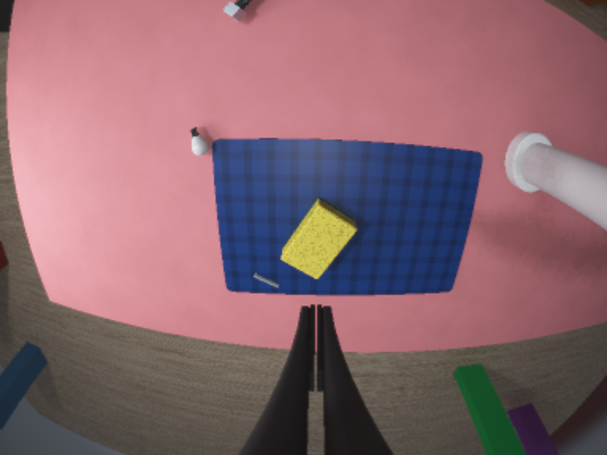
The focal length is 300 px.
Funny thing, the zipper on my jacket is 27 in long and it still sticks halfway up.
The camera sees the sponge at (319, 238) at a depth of 14.4 in.
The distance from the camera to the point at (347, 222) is 14.1 in.
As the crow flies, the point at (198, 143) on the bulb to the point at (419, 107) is 10.9 in.
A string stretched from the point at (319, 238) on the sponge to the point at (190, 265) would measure 8.3 in.
